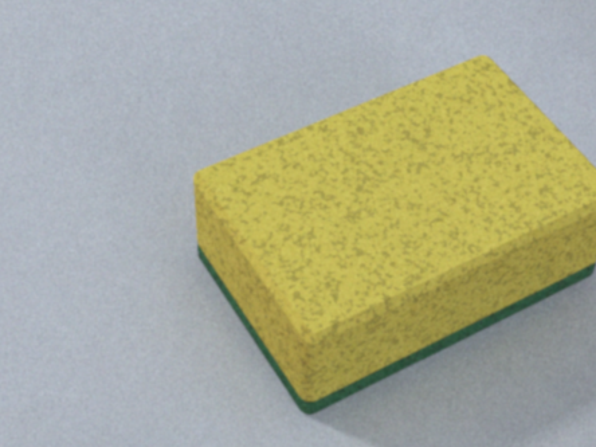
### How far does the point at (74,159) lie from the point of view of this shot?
40.3cm

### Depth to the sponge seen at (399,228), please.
34cm

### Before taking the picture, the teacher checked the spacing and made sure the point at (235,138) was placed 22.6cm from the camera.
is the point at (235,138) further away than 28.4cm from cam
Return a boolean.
false

